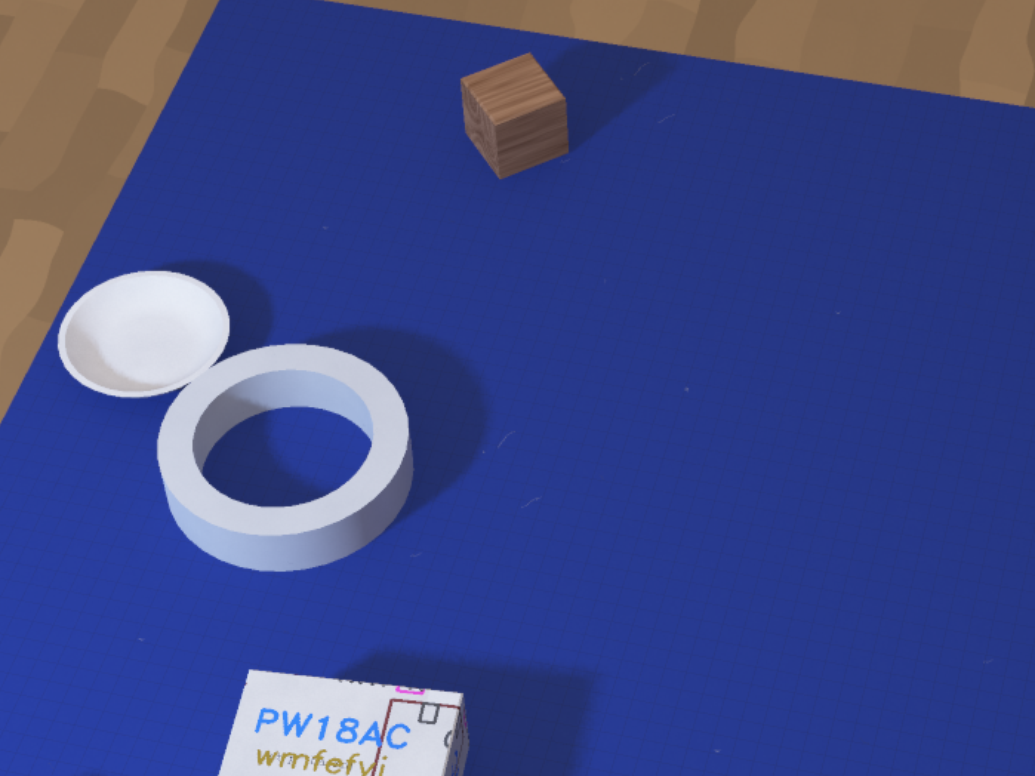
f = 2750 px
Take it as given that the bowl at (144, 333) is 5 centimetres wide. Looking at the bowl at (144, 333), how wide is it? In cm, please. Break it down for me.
True size = 5.0 cm (as stated)
No estimate is needed, so the answer is 5.0 cm.
